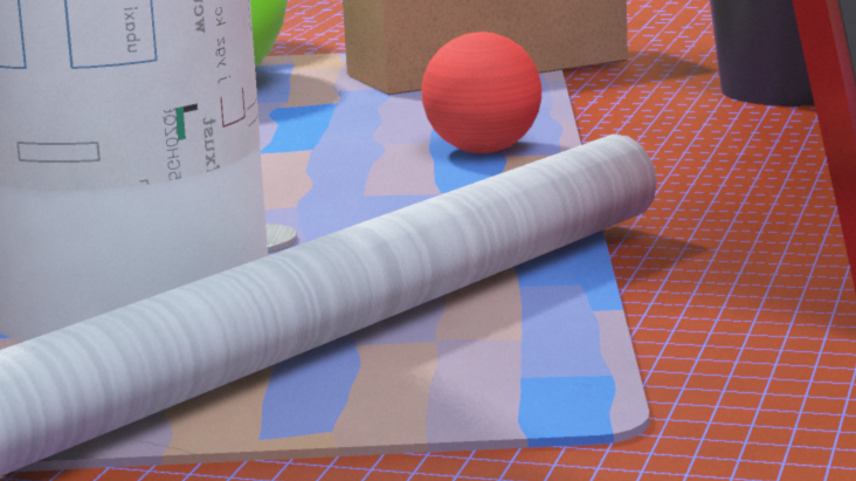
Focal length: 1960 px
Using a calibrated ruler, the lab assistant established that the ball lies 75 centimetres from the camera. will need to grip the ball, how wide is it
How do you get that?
Distance = 75.0 cm (as stated)
Edge pixels: (421, 93), (540, 93)
Size in pixels = 540 - 421 = 119 px
Actual size = distance * size in pixels / focal length = 75.0 * 119 / 1960 = 4.6 cm
